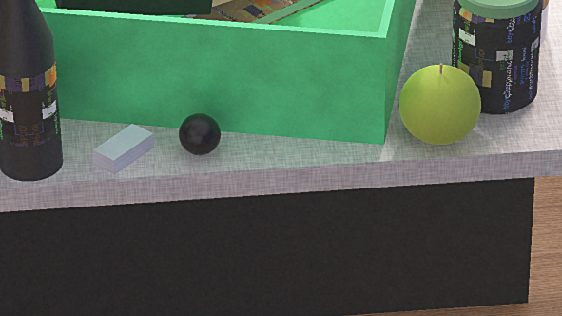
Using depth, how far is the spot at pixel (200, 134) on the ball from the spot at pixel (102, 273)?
1.1 meters

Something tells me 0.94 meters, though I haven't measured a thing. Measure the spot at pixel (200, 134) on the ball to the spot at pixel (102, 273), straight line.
1.1 meters

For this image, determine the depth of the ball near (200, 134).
2.37 meters

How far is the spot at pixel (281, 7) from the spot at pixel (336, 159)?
0.25 meters

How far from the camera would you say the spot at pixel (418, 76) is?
2.38 meters

